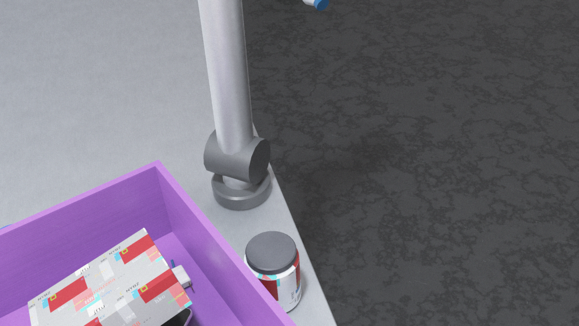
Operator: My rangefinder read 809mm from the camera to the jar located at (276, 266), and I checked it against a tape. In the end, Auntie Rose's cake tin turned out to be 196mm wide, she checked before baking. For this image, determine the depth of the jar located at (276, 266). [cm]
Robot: 80.9 centimeters
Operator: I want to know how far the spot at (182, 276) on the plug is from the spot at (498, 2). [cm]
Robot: 273.4 centimeters
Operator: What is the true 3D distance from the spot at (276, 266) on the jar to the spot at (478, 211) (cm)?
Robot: 136.7 centimeters
